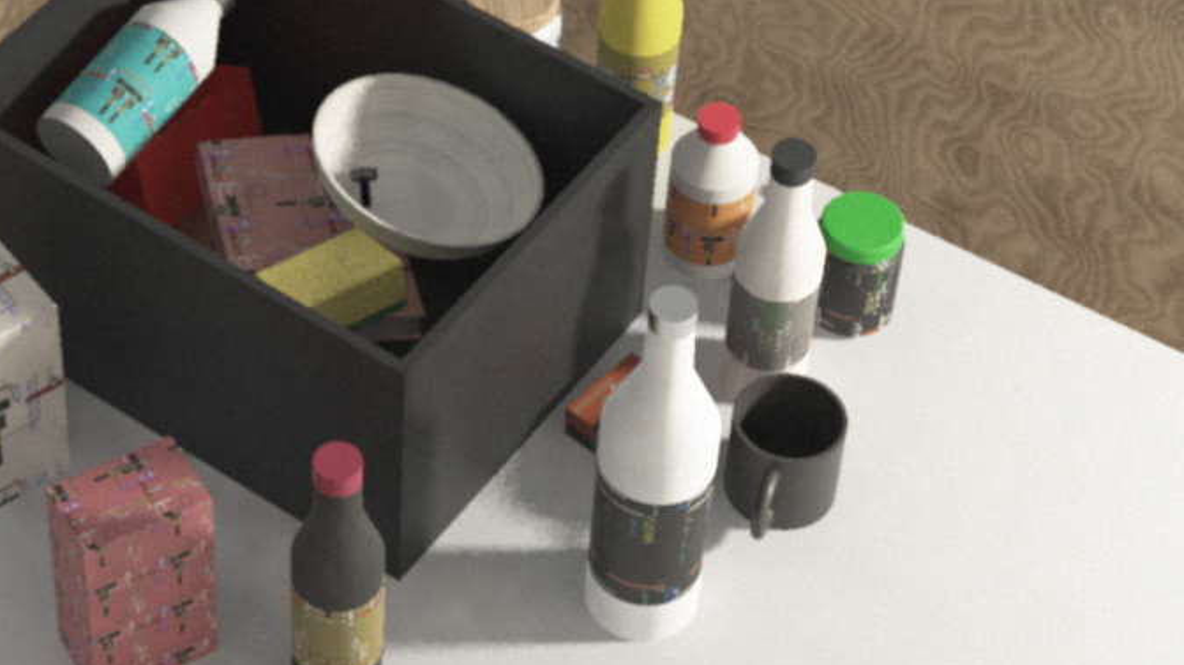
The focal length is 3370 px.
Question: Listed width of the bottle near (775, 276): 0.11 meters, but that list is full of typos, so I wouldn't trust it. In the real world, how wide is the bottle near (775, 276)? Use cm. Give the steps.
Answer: Distance ~ 230.3 cm
Edge pixels: (734, 263), (819, 275)
Size in the image = sqrt((819 - 734)**2 + (275 - 263)**2) = 86 px
Real size = distance * size in the image / focal length = 230.3 * 86 / 3370 = 5.9 cm
